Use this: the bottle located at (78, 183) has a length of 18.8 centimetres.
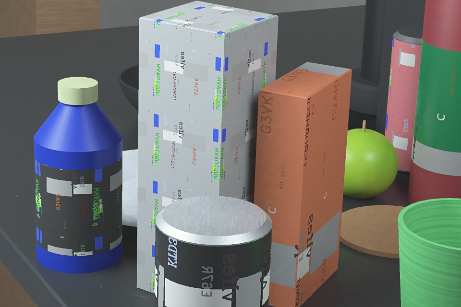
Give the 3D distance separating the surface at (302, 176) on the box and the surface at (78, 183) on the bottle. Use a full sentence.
The straight-line distance between the surface at (302, 176) on the box and the surface at (78, 183) on the bottle is 21.8 centimetres.
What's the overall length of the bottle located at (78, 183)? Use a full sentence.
The overall length of the bottle located at (78, 183) works out to 18.8 centimetres.
